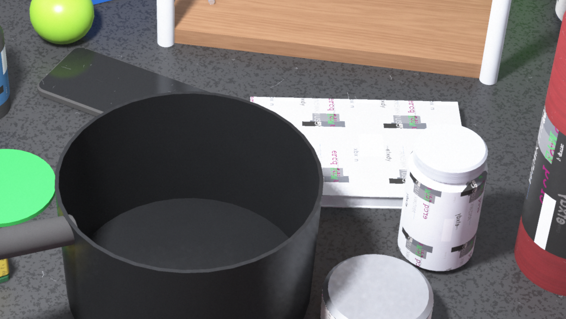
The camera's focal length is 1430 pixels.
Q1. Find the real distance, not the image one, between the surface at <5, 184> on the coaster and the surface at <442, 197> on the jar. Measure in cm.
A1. 37.4 cm

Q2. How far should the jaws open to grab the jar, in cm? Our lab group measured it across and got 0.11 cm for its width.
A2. It looks closer to 6 cm, so I'd double-check that 0.11 cm.

